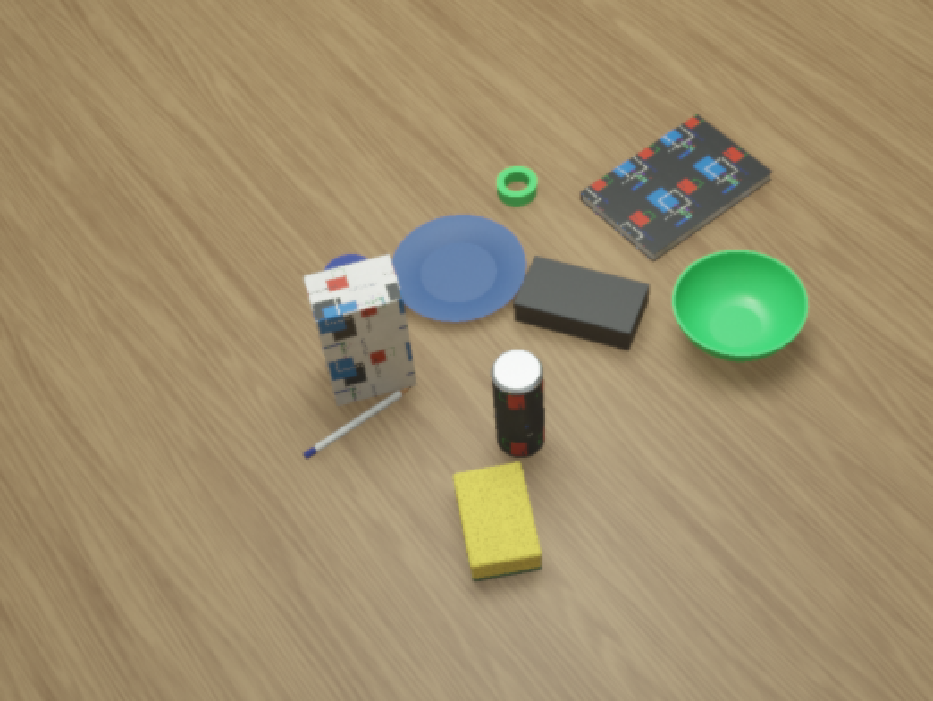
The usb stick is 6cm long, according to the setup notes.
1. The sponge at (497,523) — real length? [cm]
11
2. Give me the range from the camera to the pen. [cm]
156
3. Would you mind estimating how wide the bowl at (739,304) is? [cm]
14
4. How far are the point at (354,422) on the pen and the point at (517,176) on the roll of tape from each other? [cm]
40
